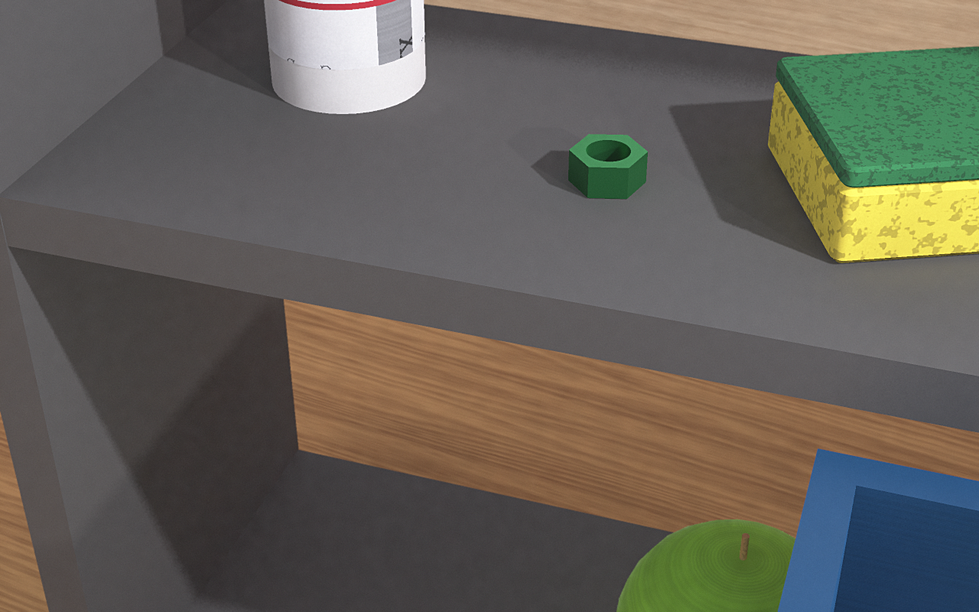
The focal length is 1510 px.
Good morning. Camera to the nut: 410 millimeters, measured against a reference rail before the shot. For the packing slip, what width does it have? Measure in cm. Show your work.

Depth ~ 41.0 cm (from the question)
Opposite edges: (568, 165), (646, 167)
Size in pixels = sqrt((646 - 568)**2 + (167 - 165)**2) = 78 px
Actual size = depth * size in pixels / focal length = 41.0 * 78 / 1510 = 2.1 cm
